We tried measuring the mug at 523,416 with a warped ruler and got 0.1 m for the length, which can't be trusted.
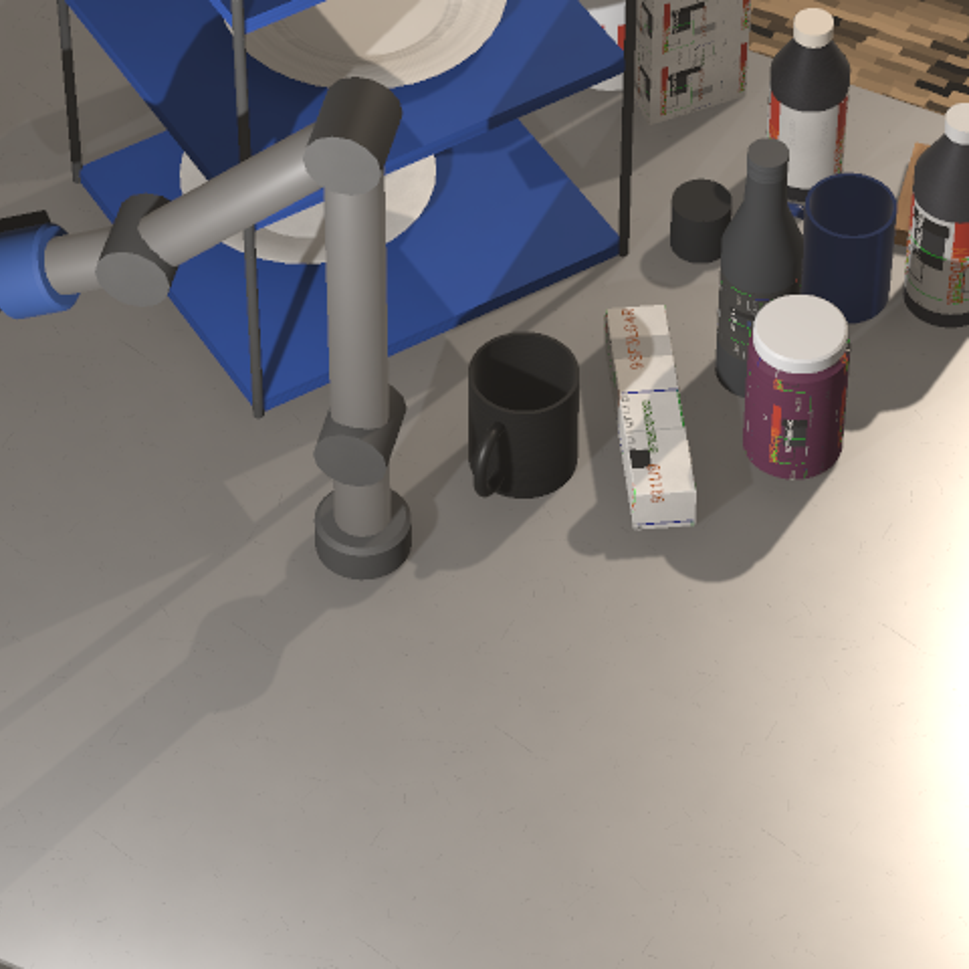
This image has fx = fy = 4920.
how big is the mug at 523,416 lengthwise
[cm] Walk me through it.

Depth ≈ 361.3 cm
Edge pixels: (523, 332), (523, 497)
Size in pixels = 497 - 332 = 165 px
True size = depth · size in pixels / focal length = 361.3 · 165 / 4920 = 12.1 cm
